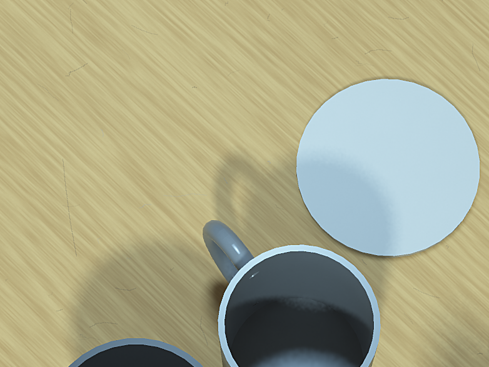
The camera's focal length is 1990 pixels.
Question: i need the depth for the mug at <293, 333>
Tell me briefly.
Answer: It's 40.4 in away.

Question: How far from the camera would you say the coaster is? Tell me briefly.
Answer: Looks like 41.1 in.

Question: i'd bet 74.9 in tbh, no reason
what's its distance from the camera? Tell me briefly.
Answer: Approximately 41.1 in.

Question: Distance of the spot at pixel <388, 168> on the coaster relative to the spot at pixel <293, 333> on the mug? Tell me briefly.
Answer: I'd say 4 in.

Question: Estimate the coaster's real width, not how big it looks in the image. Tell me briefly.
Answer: 3.8 in, roughly.

